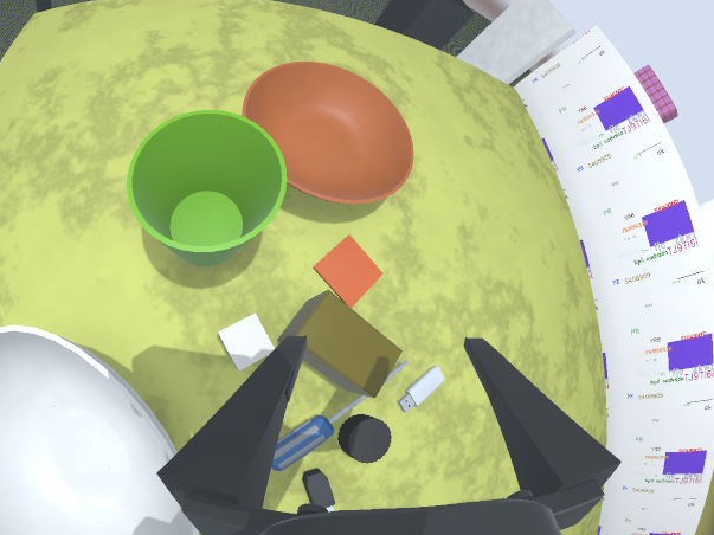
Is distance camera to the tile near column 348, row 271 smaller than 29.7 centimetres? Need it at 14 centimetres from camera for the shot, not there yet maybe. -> yes
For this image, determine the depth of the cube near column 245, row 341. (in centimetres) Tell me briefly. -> The cube near column 245, row 341 sits about 17.9 centimetres away.
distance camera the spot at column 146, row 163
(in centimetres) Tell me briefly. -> Somewhere near 13.7 centimetres.
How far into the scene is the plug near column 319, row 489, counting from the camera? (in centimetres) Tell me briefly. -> 18.2 centimetres.
